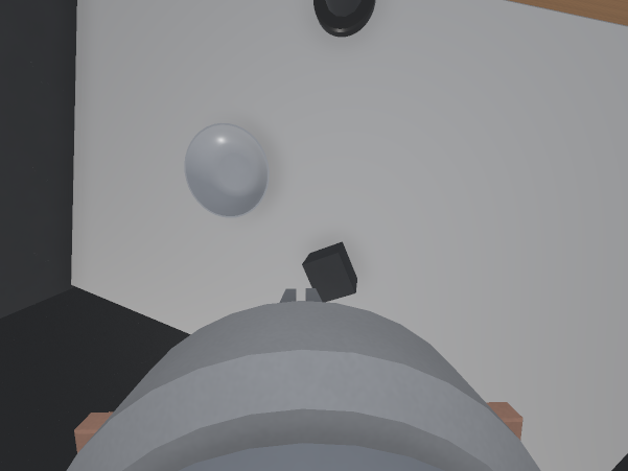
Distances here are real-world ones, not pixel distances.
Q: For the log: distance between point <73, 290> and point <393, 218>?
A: Close to 2.256 m.
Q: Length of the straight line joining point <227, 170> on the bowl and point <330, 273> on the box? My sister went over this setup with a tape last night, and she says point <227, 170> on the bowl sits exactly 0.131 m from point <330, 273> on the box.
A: Straight line: 0.131 m.
